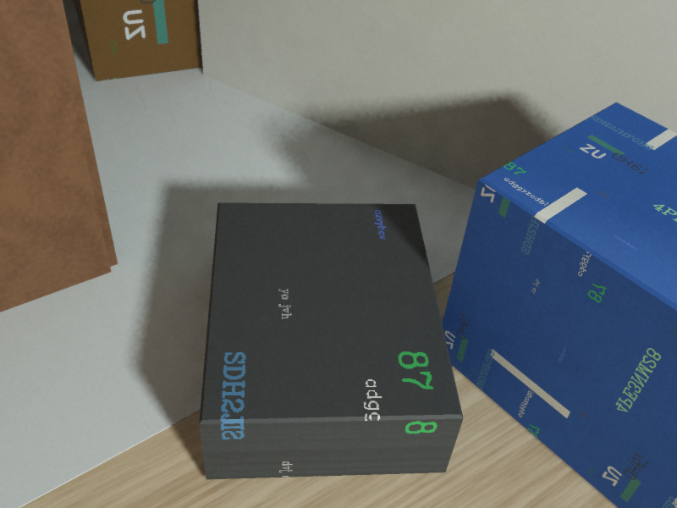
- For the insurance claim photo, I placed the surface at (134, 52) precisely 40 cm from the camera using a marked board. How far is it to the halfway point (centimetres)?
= 20
